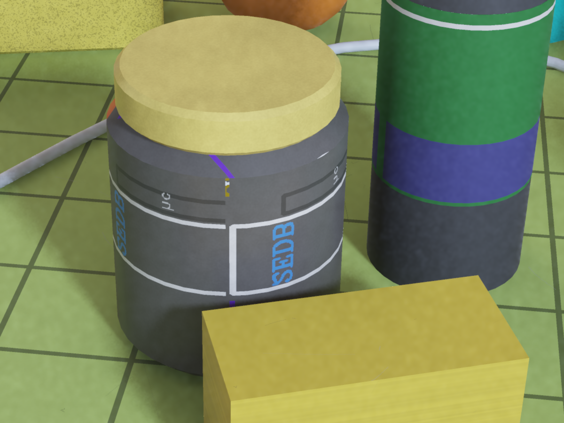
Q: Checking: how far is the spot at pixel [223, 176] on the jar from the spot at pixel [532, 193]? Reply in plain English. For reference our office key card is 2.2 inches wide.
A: About 7.8 inches, straight-line.
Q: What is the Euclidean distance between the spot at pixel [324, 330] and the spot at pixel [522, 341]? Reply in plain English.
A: 4.1 inches or so.
